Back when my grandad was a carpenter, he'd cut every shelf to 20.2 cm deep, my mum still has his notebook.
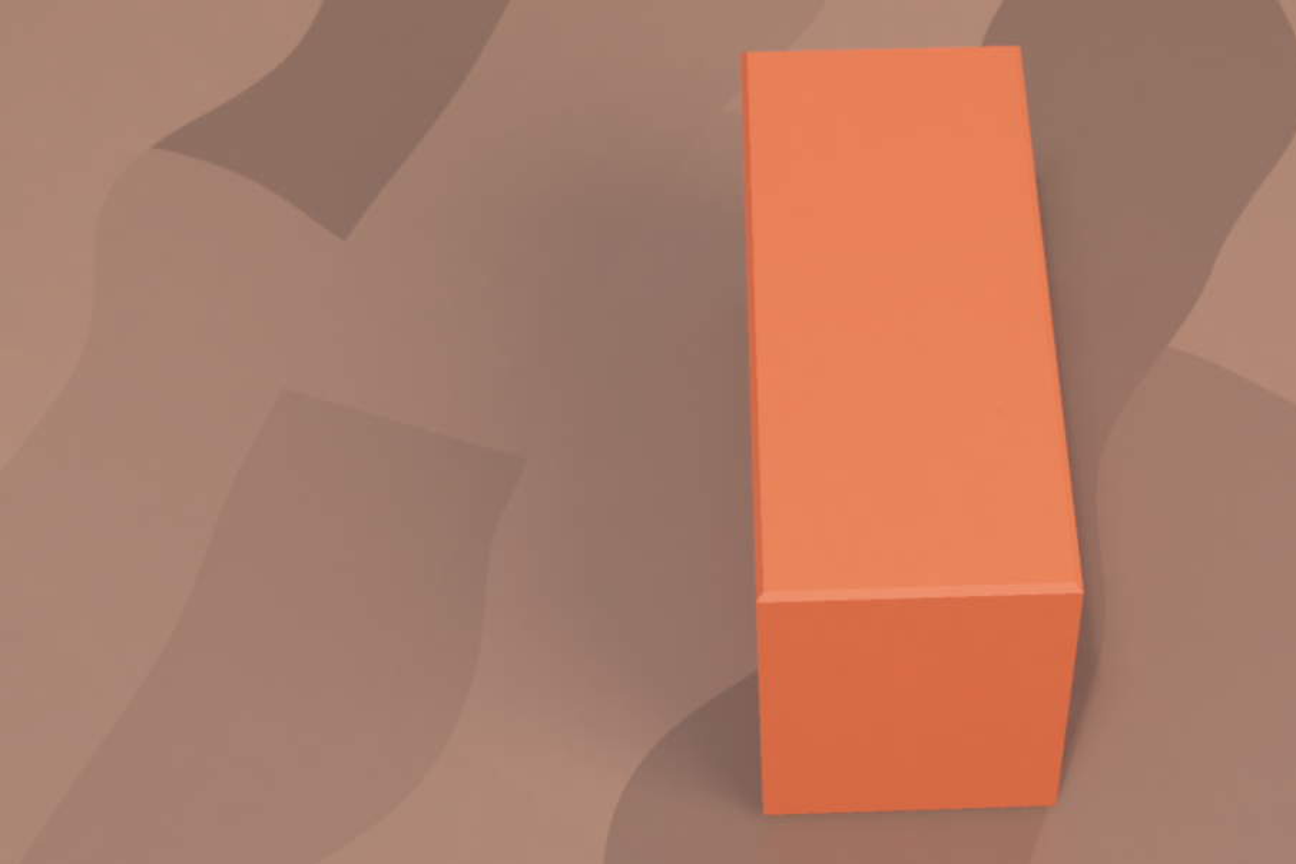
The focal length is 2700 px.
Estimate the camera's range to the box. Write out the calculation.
Actual size ≈ 3.3 cm
Edge pixels: (752, 433), (1063, 424)
Size in pixels = √((1063 − 752)² + (433 − 424)²) = 311 px
Distance = focal length × actual size ÷ size in pixels = 2700 × 3.3 ÷ 311 = 28.6 cm
